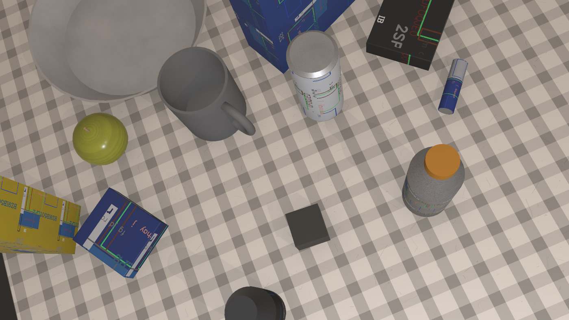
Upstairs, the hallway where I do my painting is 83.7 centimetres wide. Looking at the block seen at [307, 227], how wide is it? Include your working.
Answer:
Distance: about 58.6 cm
Opposite edges: (291, 232), (324, 221)
Apparent span = sqrt((324 - 291)^2 + (232 - 221)^2) = 35 px
Focal length: about 540 px
Actual span = distance * apparent span / focal length = 58.6 * 35 / 540 = 3.8 cm
